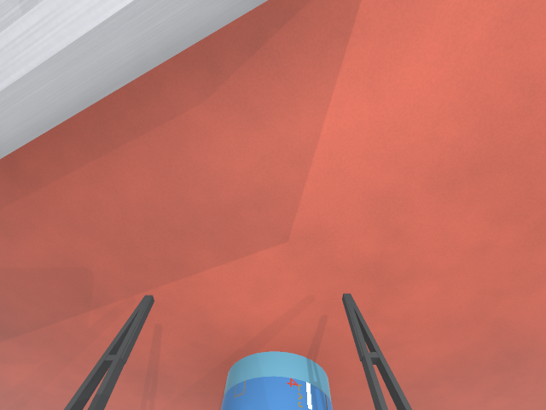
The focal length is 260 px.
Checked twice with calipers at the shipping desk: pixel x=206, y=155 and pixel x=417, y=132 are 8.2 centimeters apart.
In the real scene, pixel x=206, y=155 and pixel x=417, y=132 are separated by 8.2 centimeters, point to point.
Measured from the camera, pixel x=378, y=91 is 9.1 centimeters away.
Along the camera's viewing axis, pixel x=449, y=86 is 9 centimeters out.
